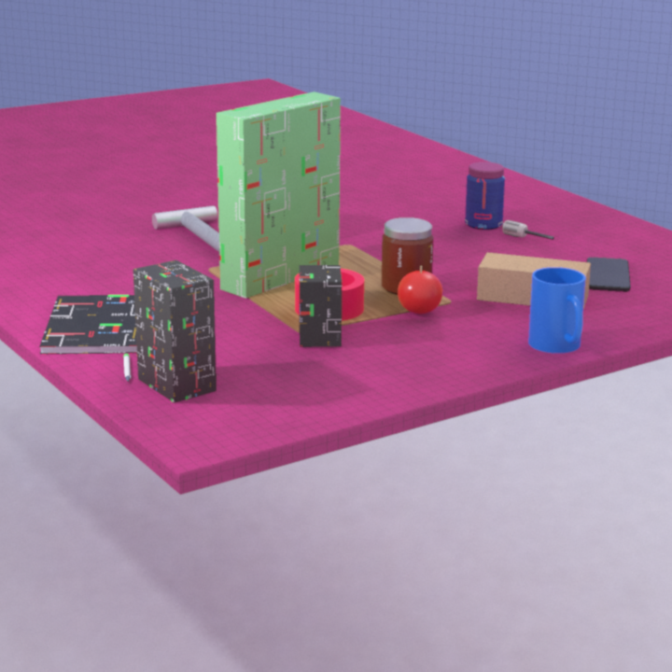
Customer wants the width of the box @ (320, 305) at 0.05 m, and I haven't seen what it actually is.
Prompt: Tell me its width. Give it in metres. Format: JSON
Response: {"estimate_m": 0.06}

